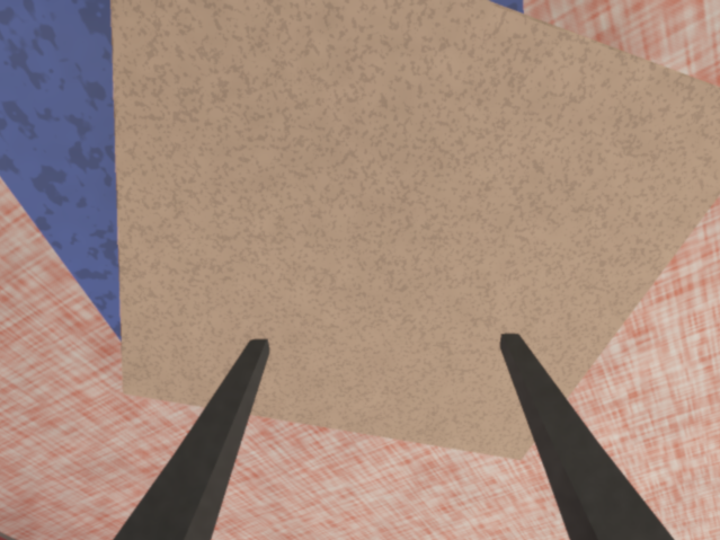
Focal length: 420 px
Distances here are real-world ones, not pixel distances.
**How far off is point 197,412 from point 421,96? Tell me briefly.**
Close to 32.5 cm.

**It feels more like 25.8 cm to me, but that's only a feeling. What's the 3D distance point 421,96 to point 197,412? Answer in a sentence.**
I'd say 32.5 cm.

